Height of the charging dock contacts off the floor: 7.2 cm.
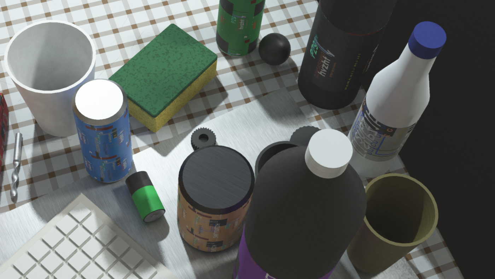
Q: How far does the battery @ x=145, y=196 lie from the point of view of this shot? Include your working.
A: Actual size: about 2.5 cm
Endpoints: (134, 201), (155, 191)
Size in the image = sqrt((155 - 134)^2 + (201 - 191)^2) = 23 px
Focal length: about 720 px
Distance = focal length * actual size / size in the image = 720 * 2.5 / 23 = 78.3 cm
